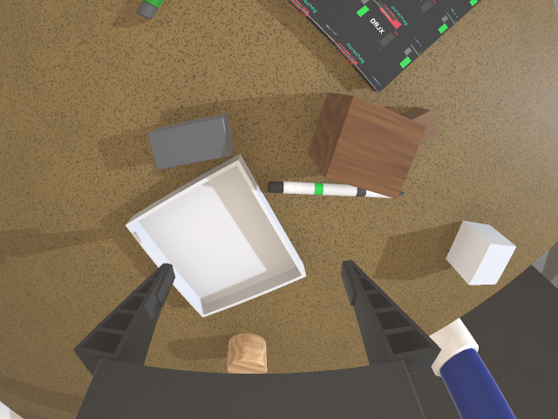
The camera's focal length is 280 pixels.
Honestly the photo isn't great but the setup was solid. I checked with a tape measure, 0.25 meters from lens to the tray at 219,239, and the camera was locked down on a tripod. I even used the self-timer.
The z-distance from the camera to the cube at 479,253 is 0.231 meters.
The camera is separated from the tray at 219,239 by 0.25 meters.
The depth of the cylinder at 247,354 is 0.279 meters.
